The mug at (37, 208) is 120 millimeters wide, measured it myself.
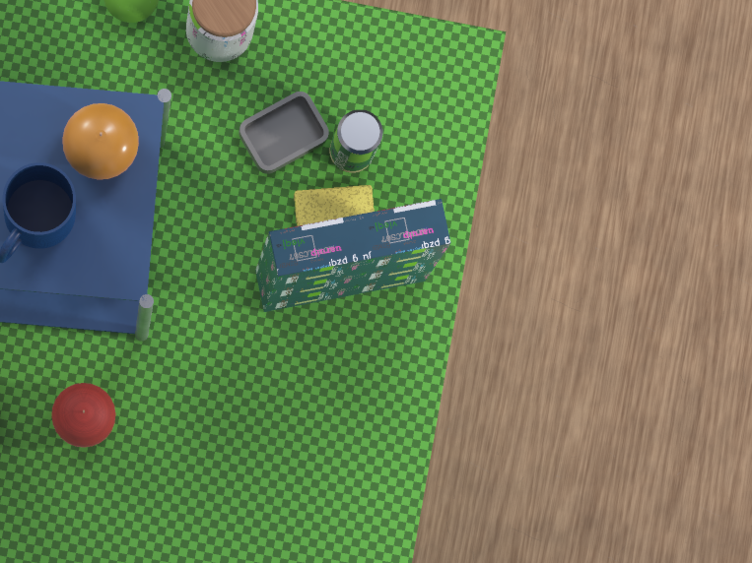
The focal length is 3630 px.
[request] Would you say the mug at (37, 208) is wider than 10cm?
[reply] yes
